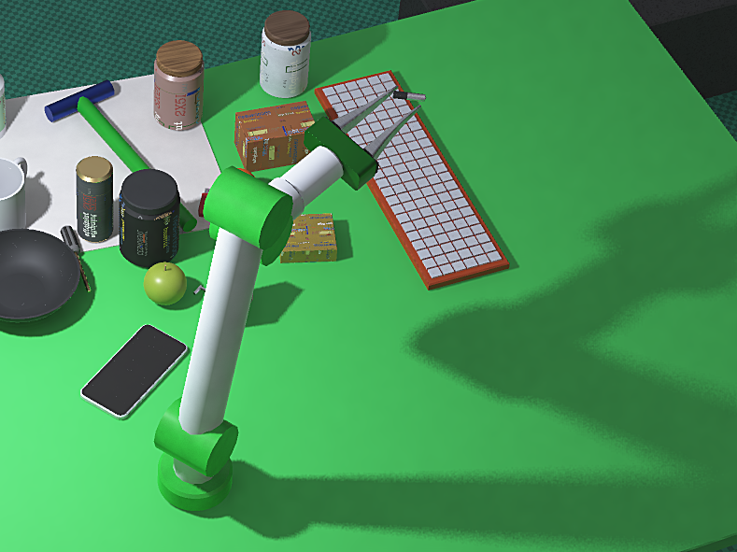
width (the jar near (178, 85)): 0.07 metres
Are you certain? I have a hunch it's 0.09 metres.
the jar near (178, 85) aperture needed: 0.07 metres
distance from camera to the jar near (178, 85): 3.6 metres
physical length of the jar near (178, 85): 0.14 metres
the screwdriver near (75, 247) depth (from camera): 3.48 metres
